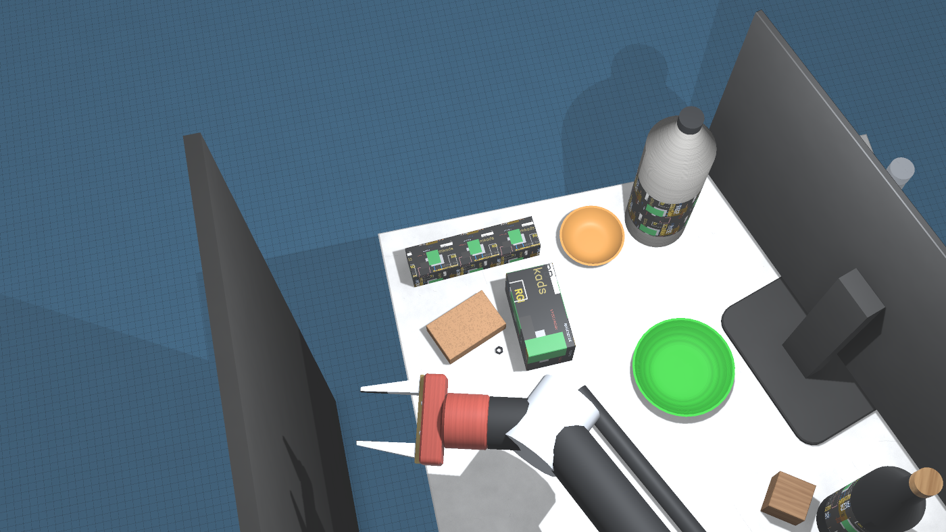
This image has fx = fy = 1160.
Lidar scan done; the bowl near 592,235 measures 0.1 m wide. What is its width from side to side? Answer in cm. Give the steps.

Real size ~ 10.0 cm (given)
So the width is 10.0 cm.
